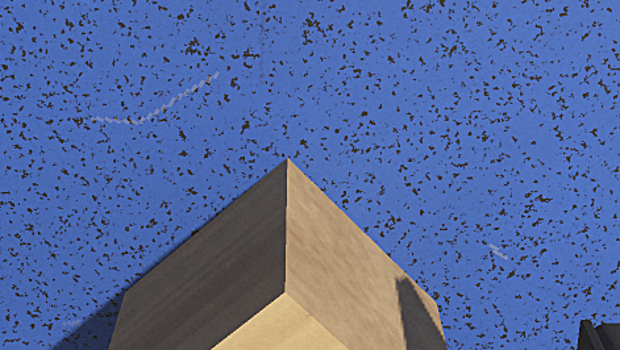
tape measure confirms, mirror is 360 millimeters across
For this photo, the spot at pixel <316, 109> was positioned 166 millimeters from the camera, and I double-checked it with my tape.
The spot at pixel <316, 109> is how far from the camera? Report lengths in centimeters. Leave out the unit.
16.6
